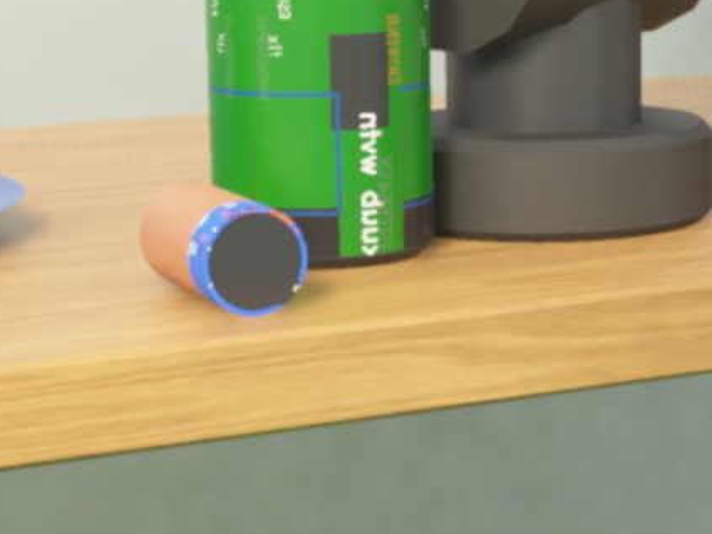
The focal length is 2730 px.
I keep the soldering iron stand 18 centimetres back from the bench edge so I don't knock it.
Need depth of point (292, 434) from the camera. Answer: about 158.4 centimetres
